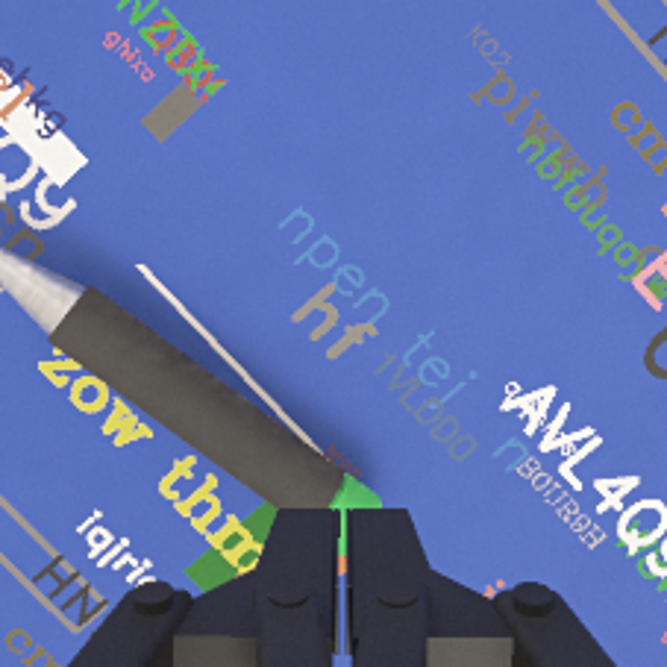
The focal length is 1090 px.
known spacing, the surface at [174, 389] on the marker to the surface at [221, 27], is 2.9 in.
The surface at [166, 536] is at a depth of 9.8 in.
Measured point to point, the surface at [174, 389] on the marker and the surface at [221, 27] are 2.9 in apart.
